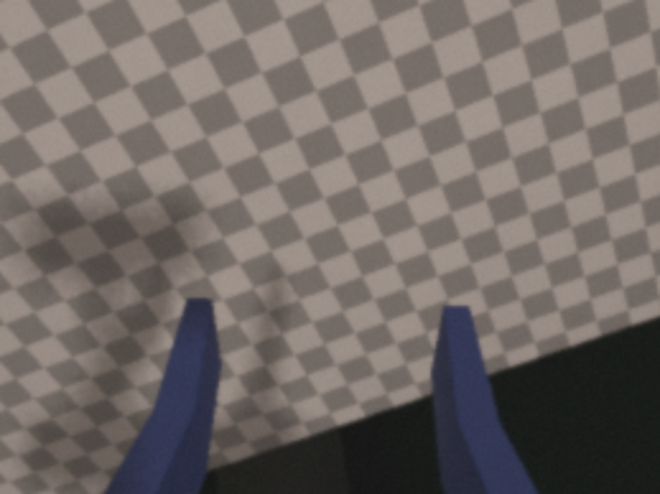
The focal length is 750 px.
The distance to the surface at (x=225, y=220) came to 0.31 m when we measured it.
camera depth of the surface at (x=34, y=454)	0.38 m.
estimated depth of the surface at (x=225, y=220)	0.31 m.
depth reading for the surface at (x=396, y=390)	0.38 m.
